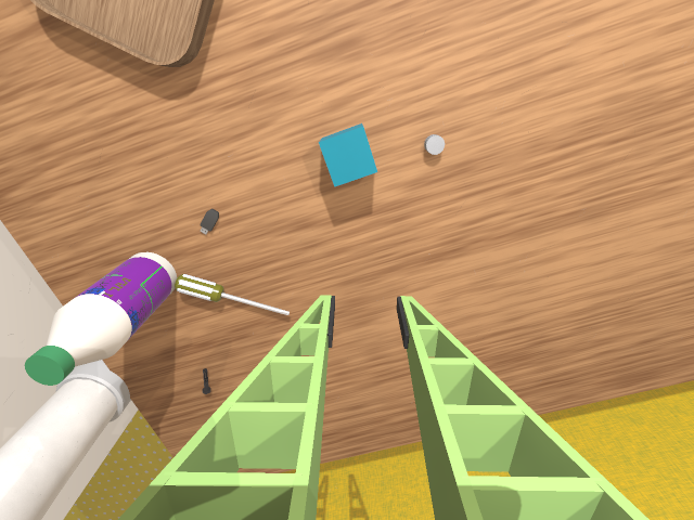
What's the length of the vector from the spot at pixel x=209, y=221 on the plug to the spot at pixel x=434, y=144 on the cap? Looks like 25.8 cm.
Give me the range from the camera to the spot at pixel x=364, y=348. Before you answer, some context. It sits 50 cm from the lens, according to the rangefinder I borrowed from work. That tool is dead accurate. That's 50 cm.
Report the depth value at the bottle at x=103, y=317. That's 33.6 cm.
